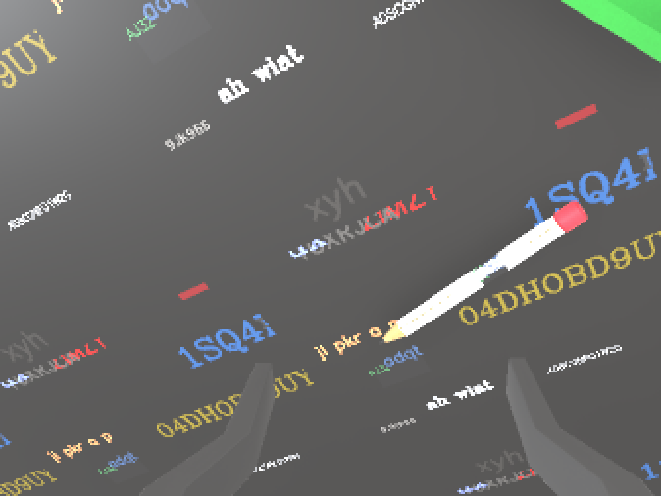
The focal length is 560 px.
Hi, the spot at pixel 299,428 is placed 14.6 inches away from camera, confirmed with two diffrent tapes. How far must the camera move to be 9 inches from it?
5.6 inches

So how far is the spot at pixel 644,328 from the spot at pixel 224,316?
9.4 inches

